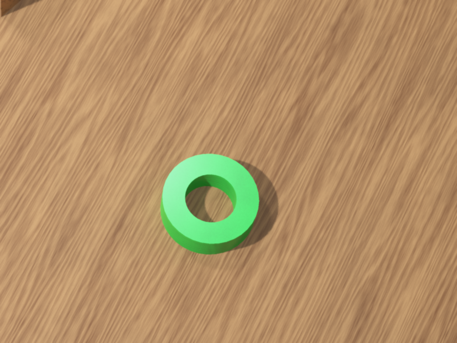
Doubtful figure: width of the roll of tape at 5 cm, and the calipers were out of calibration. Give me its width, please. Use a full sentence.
The width across the roll of tape works out to 6 cm.
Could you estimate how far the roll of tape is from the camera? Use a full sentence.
Seen from the camera, the roll of tape lies at a depth of 115 cm.
